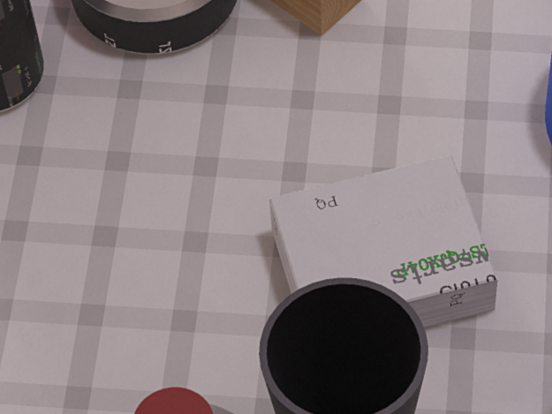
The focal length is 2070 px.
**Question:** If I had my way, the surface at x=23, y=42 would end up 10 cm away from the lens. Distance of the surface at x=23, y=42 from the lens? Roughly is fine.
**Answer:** About 99 cm

